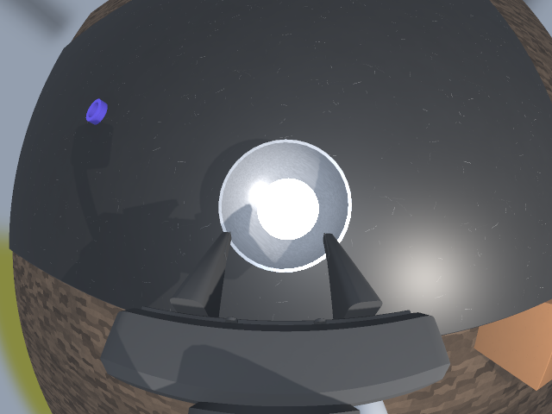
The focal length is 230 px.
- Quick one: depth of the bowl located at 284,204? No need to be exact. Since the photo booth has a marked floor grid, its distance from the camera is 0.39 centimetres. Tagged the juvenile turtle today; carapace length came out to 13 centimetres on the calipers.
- That 0.39 centimetres doesn't fit this picture. I'd estimate 23 centimetres.
